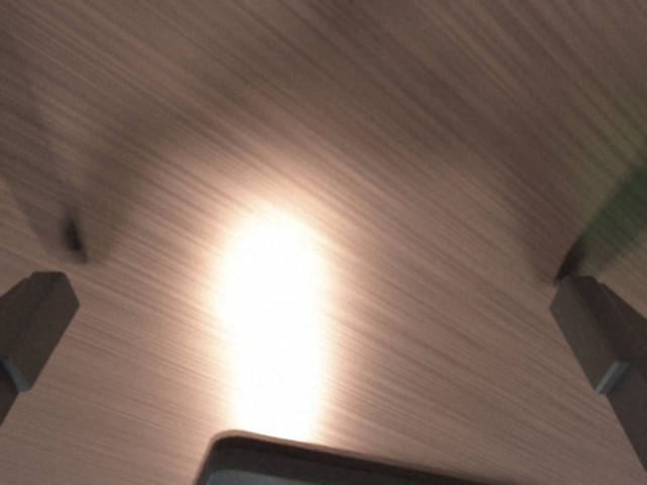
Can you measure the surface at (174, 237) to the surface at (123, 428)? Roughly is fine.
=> 9 centimeters
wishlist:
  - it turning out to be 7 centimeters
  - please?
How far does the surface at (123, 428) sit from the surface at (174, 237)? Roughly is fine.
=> 9 centimeters
